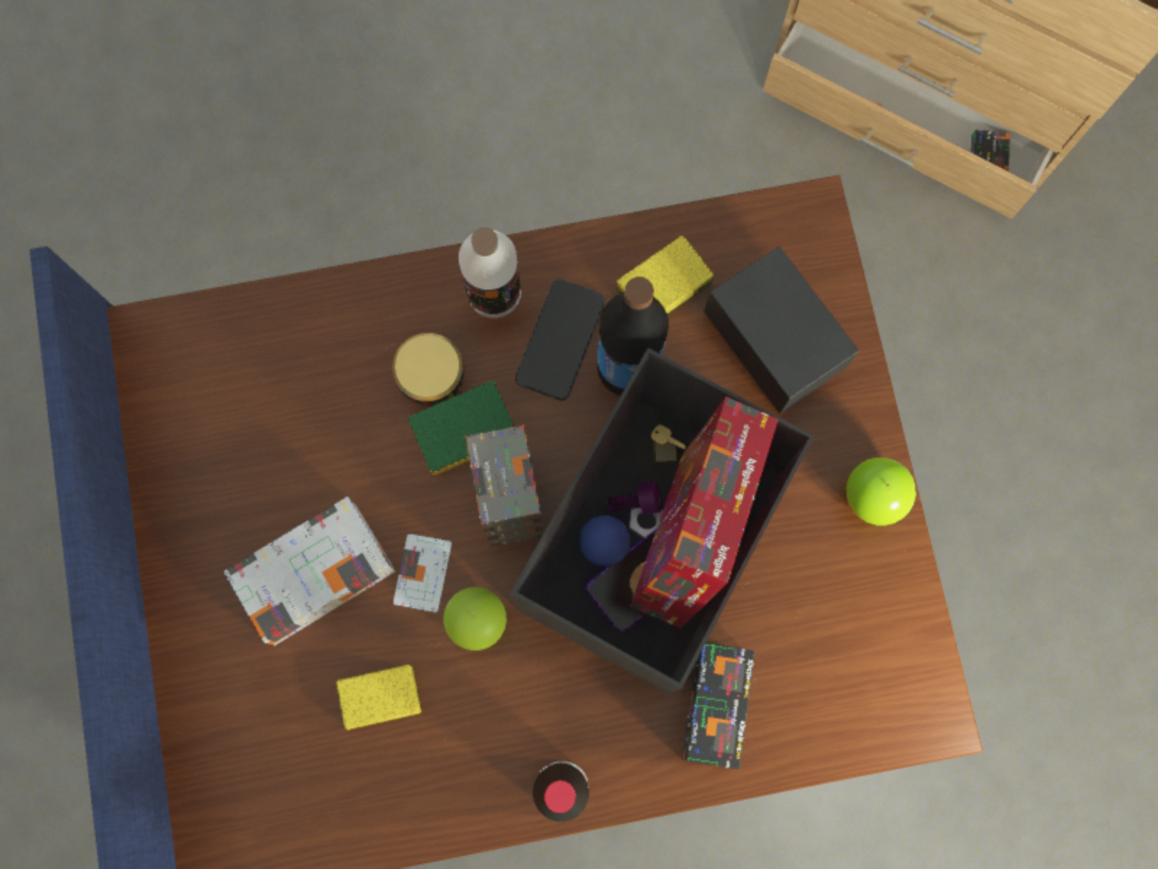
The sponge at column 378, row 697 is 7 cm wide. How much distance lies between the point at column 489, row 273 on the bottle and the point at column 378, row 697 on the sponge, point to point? 63 cm
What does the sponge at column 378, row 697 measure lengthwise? 11 cm
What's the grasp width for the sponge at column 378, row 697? 7 cm
